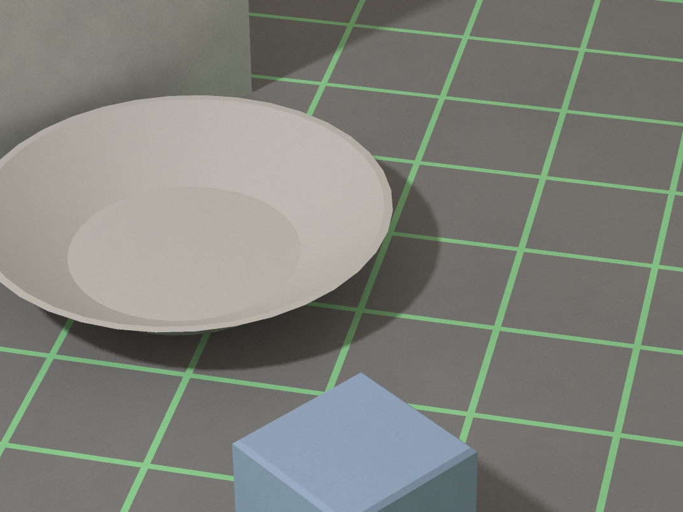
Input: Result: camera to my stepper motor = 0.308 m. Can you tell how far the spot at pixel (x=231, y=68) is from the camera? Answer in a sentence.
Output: The distance from the camera to the spot at pixel (x=231, y=68) is 0.961 m.
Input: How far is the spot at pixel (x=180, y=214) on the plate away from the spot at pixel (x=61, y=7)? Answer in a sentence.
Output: The straight-line distance between the spot at pixel (x=180, y=214) on the plate and the spot at pixel (x=61, y=7) is 0.088 m.
